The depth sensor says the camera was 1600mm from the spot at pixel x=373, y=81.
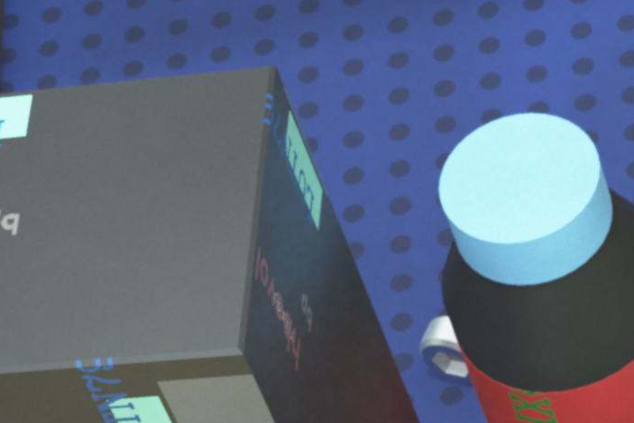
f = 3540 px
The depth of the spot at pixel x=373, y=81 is 1600mm.
